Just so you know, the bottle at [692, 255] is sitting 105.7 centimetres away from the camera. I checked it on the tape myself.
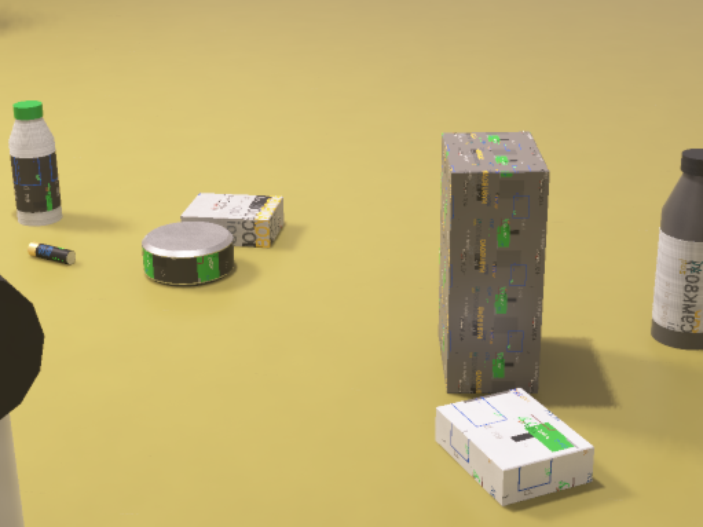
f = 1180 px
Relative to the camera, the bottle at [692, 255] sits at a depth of 105.7 centimetres.
